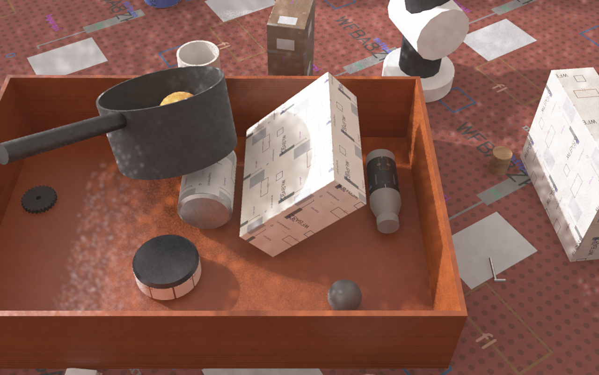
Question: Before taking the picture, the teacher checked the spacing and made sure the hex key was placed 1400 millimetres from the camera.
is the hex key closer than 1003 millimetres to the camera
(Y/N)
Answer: N.

